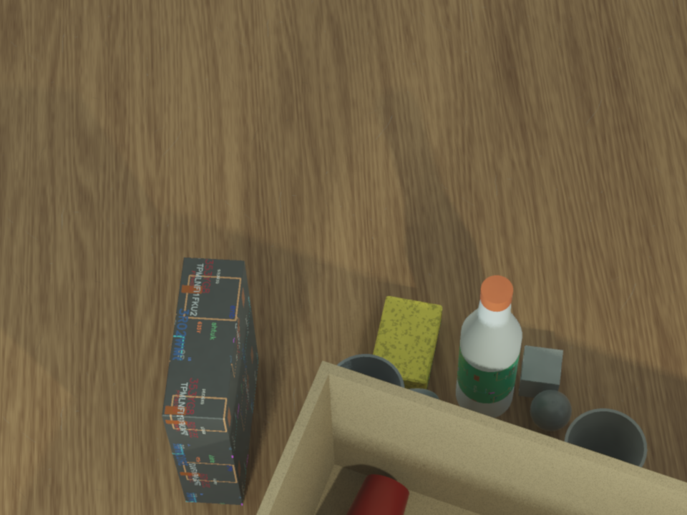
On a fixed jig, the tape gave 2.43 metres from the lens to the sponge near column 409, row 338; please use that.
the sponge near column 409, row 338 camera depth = 2.43 metres
